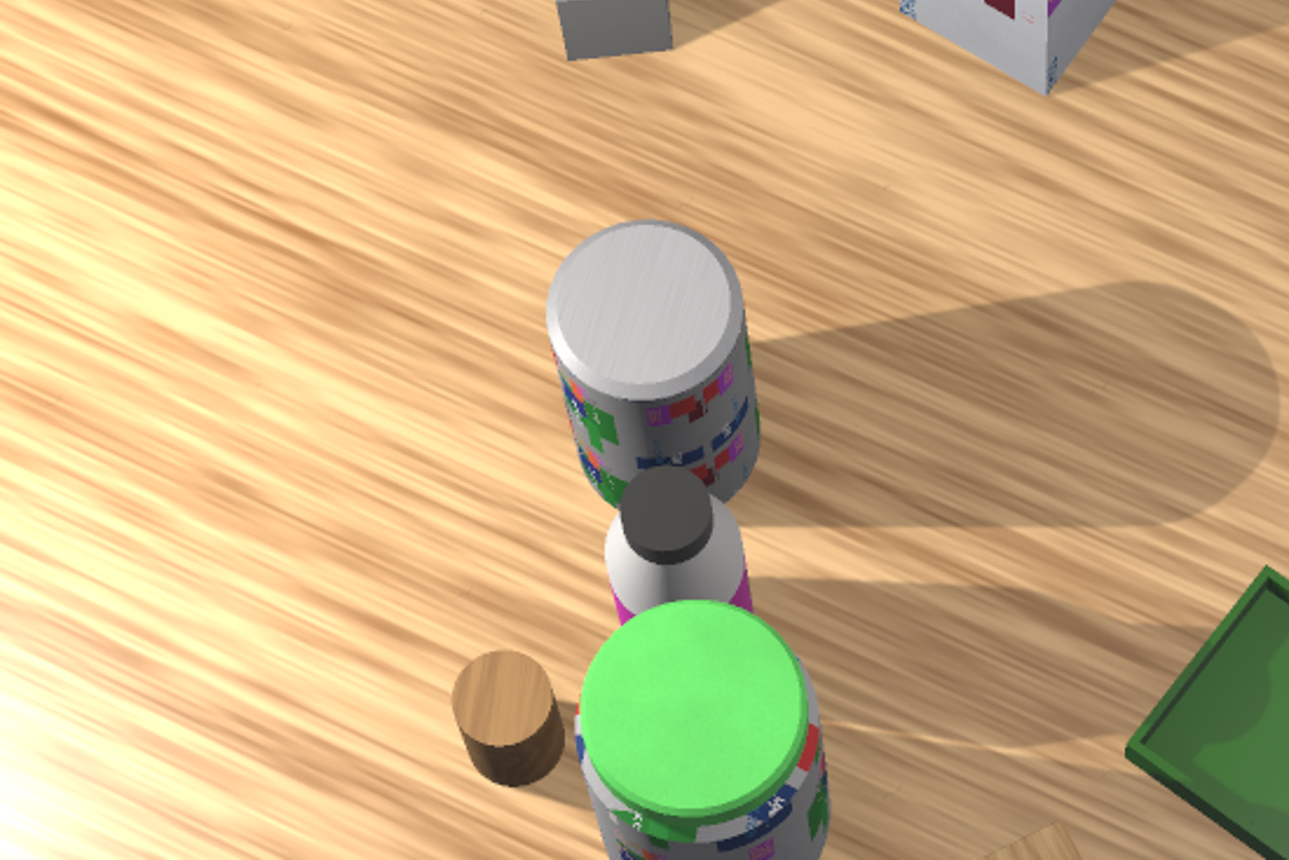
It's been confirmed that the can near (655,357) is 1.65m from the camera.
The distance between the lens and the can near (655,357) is 1.65m.
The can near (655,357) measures 0.07m across.
